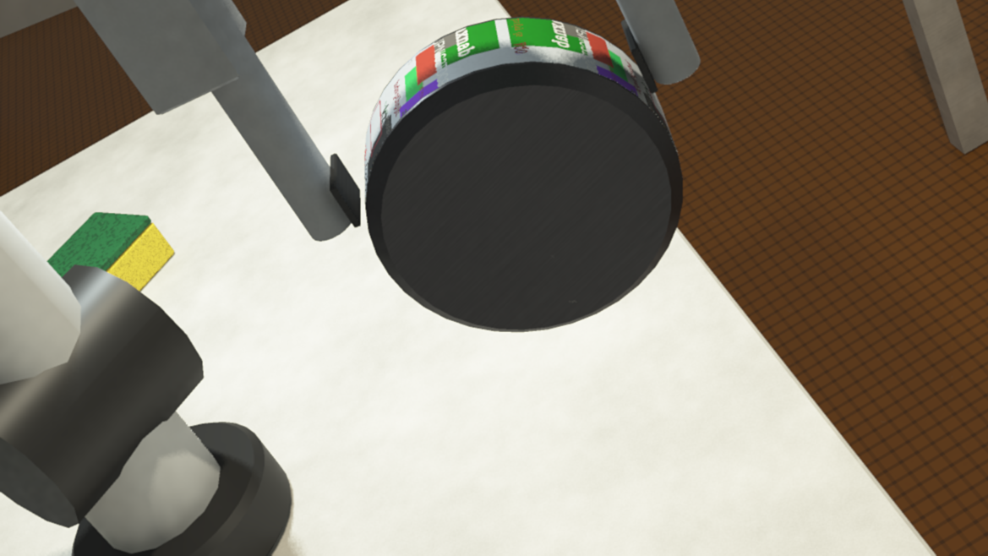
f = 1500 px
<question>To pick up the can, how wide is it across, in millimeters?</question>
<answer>Around 83 millimetres across.</answer>
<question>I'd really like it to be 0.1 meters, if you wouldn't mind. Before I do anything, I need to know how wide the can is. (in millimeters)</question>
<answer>Maybe 83 millimetres.</answer>
